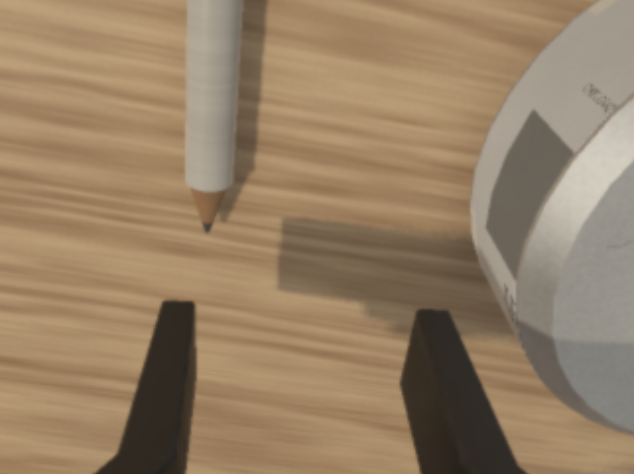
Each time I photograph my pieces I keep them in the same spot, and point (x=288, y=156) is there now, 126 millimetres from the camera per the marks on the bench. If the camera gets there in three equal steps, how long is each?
42 millimetres

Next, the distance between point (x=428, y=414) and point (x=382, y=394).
approximately 64 millimetres

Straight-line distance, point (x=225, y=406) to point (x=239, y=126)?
approximately 74 millimetres

